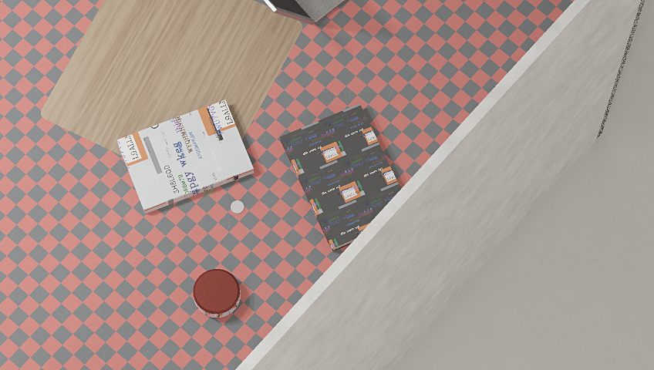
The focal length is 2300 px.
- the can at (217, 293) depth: 416 cm
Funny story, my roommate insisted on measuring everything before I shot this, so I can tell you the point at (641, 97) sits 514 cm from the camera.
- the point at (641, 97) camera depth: 514 cm
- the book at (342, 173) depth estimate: 425 cm
